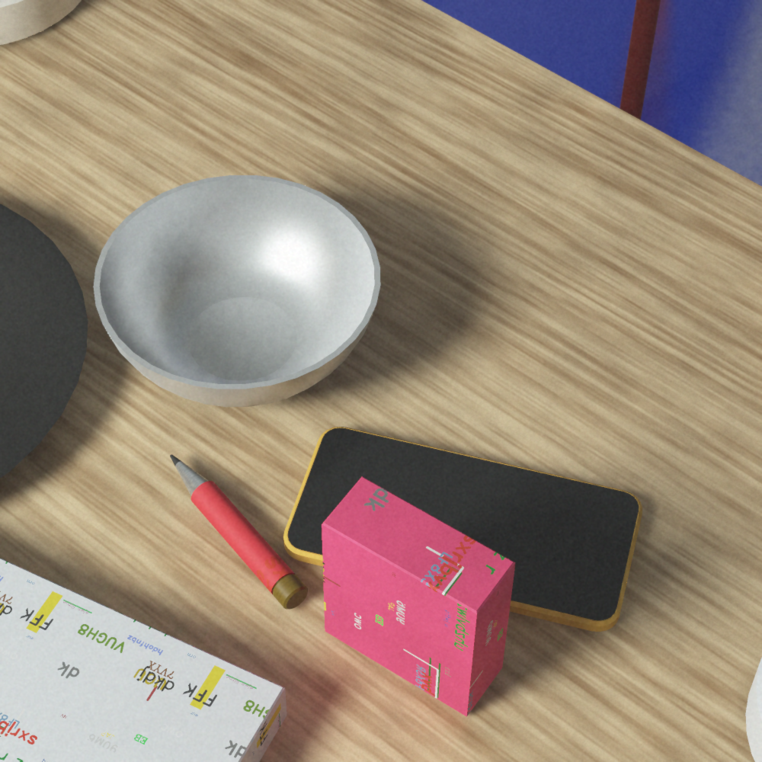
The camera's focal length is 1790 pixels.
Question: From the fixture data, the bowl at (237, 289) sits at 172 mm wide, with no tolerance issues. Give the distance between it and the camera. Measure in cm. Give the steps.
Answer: Real size = 17.2 cm (as stated)
Opposite edges: (94, 291), (379, 291)
Size in the image = 379 - 94 = 285 px
Depth = focal length × real size / size in the image = 1790 × 17.2 / 285 = 108.0 cm
